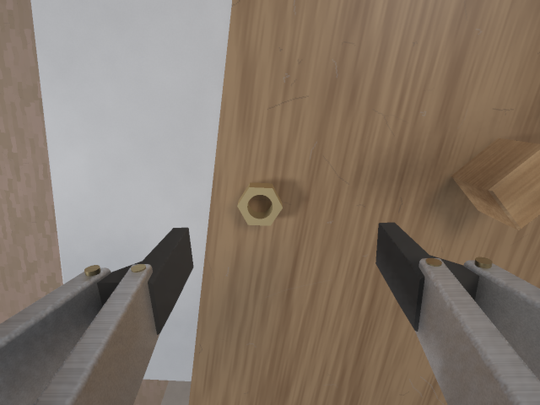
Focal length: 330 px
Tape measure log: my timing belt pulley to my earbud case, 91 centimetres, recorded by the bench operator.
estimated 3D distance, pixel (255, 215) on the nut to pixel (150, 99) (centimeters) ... 9.9
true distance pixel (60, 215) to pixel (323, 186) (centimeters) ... 18.3
